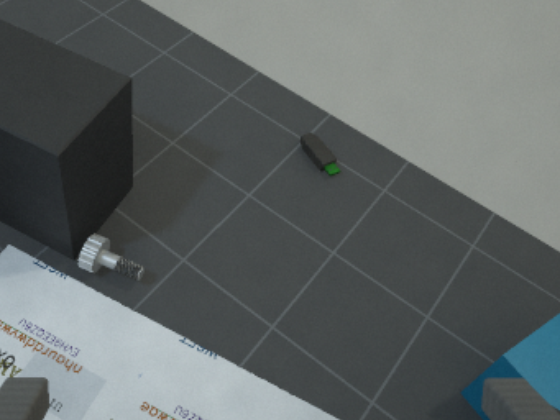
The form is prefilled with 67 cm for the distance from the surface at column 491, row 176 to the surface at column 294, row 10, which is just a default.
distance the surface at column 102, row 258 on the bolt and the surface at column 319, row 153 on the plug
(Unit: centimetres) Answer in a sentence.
The 3D distance between the surface at column 102, row 258 on the bolt and the surface at column 319, row 153 on the plug comes to 14.9 cm.

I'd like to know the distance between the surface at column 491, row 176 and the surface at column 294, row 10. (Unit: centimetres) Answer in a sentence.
From the surface at column 491, row 176 to the surface at column 294, row 10 it is 68.8 cm.

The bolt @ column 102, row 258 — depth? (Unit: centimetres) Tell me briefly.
The bolt @ column 102, row 258 sits 31.8 cm from the camera.

